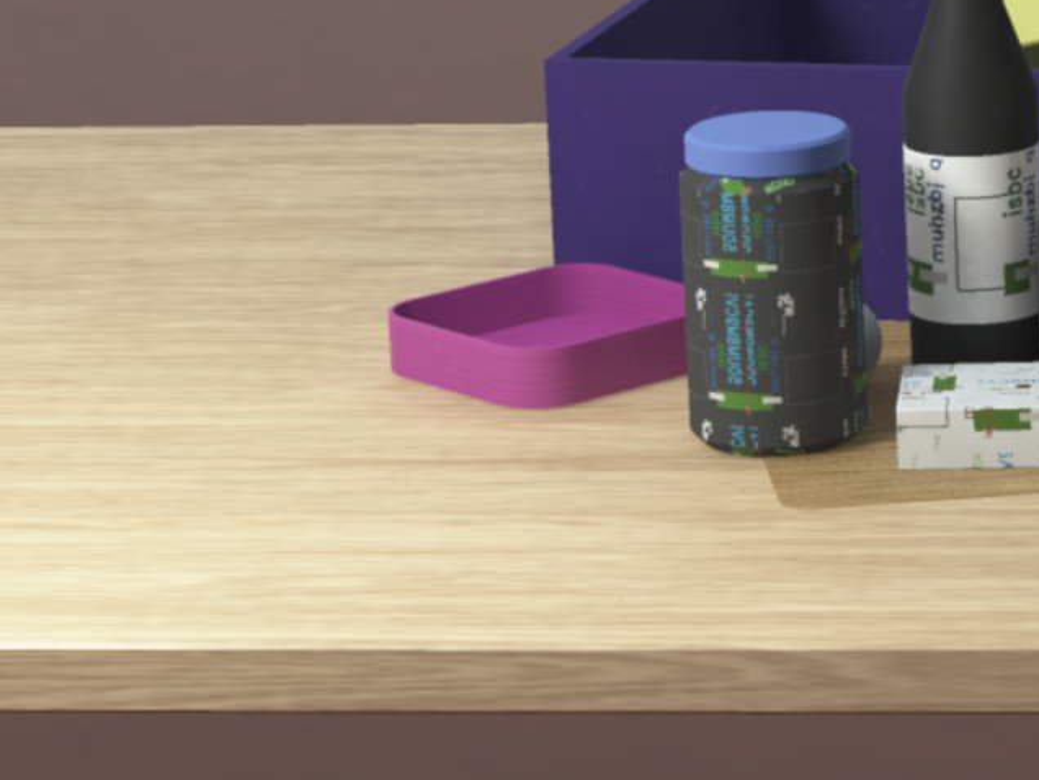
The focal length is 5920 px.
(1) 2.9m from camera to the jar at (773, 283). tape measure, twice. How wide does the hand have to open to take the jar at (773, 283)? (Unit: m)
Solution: 0.09m
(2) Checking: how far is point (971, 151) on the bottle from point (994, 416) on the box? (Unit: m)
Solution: 0.15m
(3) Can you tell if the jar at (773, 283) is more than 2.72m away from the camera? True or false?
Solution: True
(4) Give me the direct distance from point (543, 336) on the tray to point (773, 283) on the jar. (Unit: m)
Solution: 0.29m
